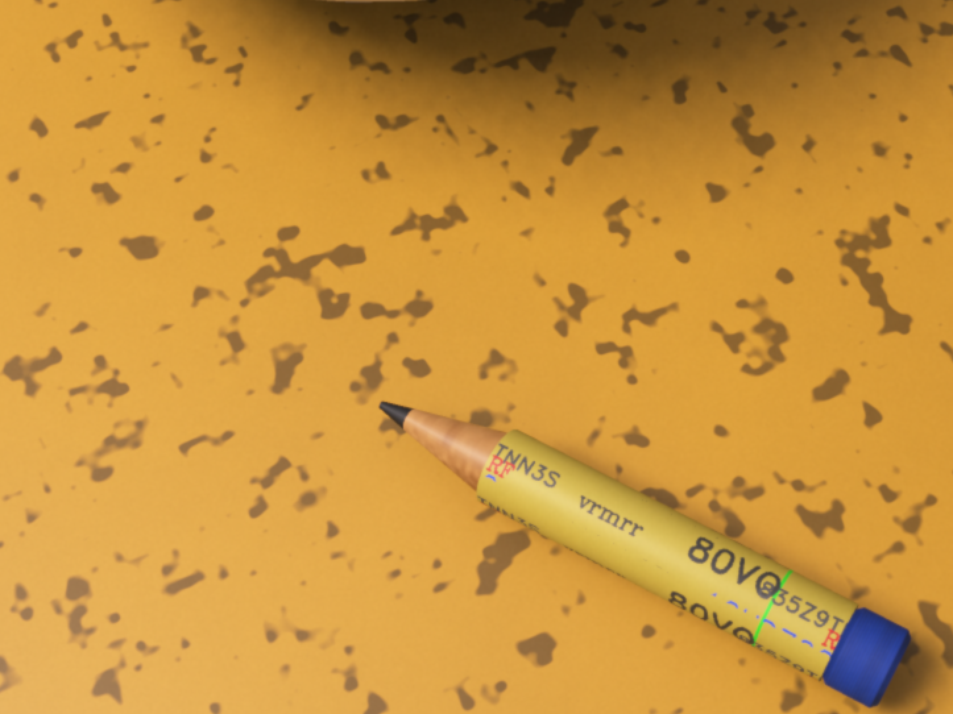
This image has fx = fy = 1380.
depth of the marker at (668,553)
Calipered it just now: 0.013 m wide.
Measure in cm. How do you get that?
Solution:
Actual size ≈ 1.3 cm (from the question)
Edges: (618, 574), (656, 501)
Size in the image = √((656 - 618)² + (574 - 501)²) = 82 px
Depth = focal length · actual size / size in the image = 1380 · 1.3 / 82 = 21.9 cm
